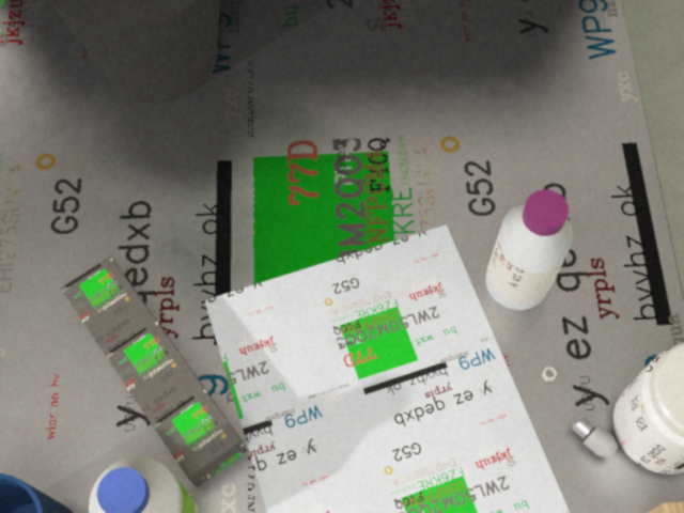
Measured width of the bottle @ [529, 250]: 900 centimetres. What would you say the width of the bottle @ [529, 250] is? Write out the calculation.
900 centimetres can't be right, so I'll go by the picture.
Distance from the camera ≈ 67.2 cm
Opposite edges: (499, 233), (561, 264)
Apparent size = √((561 − 499)² + (264 − 233)²) = 69 px
Focal length ≈ 930 px
Physical size = distance from the camera × apparent size / focal length = 67.2 × 69 / 930 = 5.0 cm
